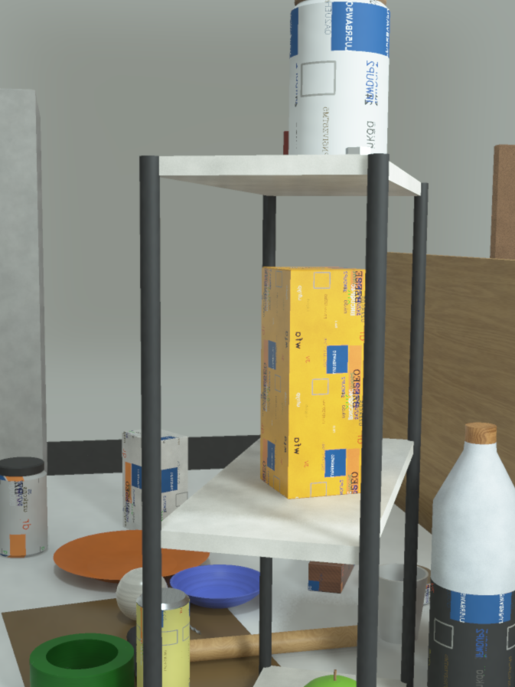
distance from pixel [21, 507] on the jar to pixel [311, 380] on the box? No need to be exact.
0.83 m.
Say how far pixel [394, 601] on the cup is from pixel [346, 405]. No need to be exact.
0.47 m.
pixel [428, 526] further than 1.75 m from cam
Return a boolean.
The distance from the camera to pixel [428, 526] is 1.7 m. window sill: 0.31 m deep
False.
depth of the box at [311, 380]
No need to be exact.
0.76 m.
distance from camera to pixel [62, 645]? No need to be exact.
1.03 m.
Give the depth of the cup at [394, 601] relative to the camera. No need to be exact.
1.13 m.
